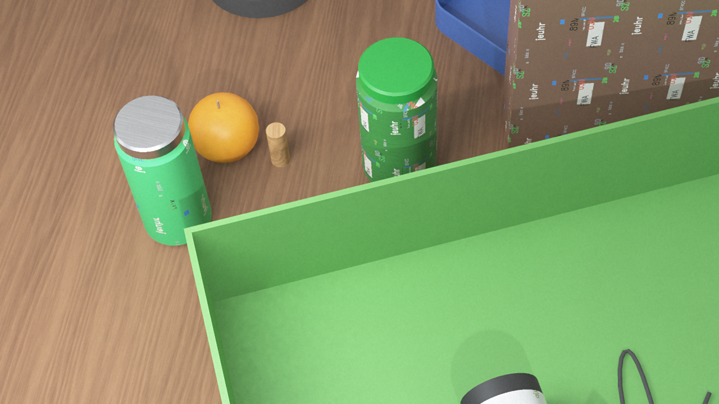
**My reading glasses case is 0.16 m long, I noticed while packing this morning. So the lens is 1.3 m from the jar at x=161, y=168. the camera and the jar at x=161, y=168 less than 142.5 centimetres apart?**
Yes.

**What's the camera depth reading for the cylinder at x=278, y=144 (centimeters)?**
145.1

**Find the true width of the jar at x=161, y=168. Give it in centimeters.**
7.8

